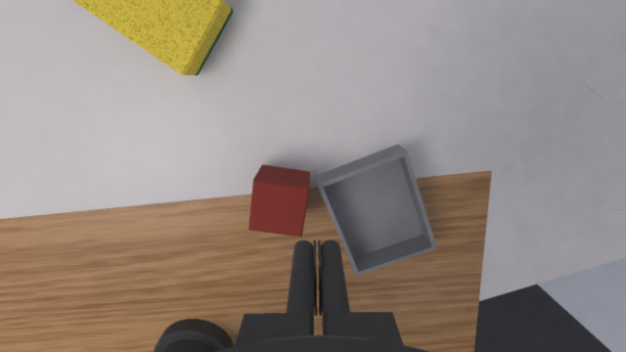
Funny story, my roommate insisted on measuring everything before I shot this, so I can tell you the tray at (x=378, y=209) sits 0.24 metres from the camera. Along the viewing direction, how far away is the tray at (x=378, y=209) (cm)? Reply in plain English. 24 cm from the camera.
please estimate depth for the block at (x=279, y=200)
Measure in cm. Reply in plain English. 19.8 cm.
